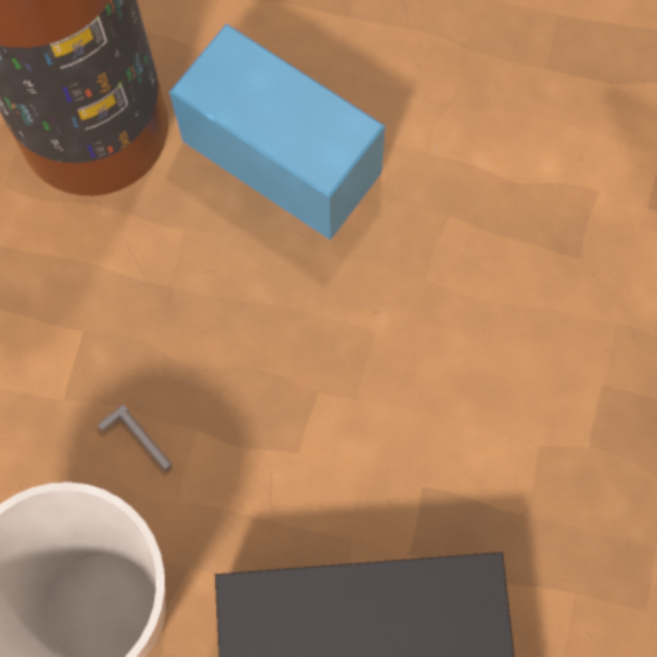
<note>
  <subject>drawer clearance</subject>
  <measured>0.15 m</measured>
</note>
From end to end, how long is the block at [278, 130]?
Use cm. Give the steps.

Depth ~ 64.1 cm
Opposite edges: (187, 69), (367, 189)
Span in the image = sqrt((367 - 187)**2 + (189 - 69)**2) = 216 px
Focal length ~ 1350 px
Actual span = depth * span in the image / focal length = 64.1 * 216 / 1350 = 10.3 cm
